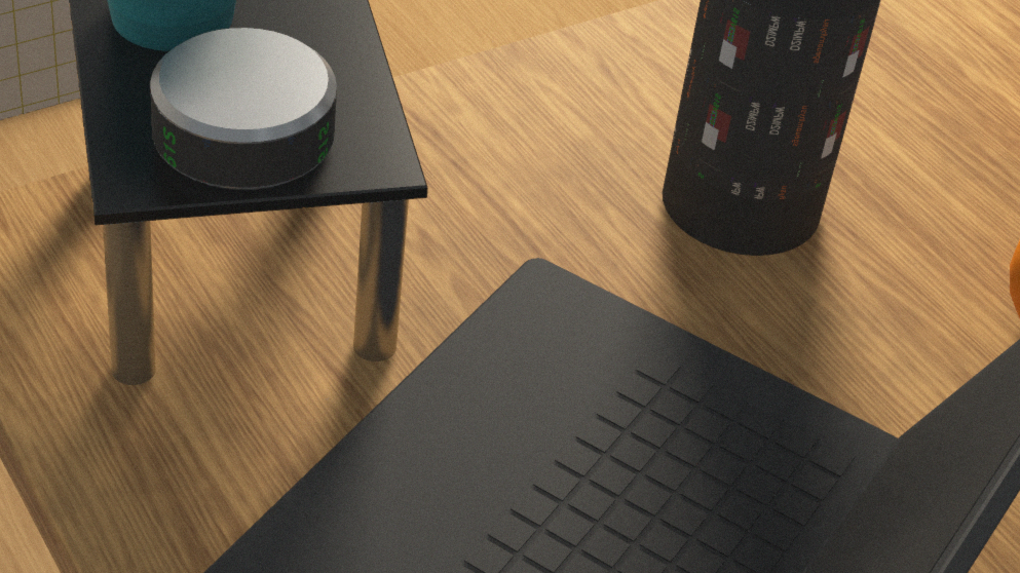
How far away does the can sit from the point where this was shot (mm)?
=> Approx. 845 millimetres
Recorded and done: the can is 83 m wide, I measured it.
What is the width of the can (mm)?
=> 83 m can't be right. It looks like about 83 millimetres.
